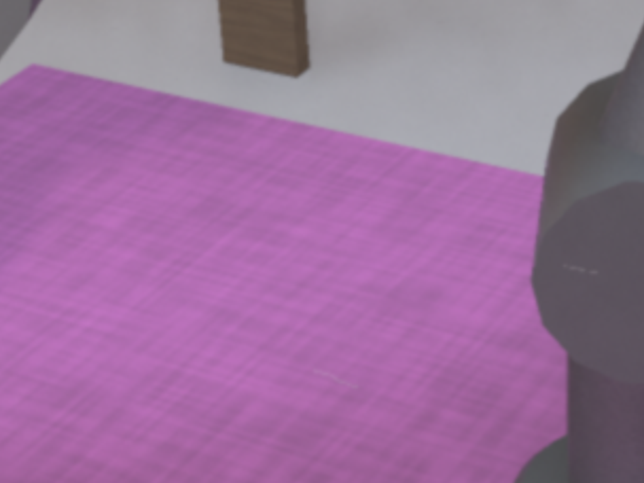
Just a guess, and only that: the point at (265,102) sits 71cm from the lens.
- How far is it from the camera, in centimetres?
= 306.1
